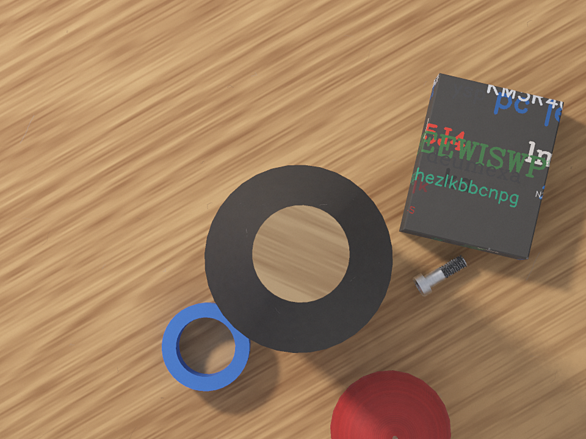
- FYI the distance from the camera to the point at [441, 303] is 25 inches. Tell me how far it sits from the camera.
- The depth is 25 inches.
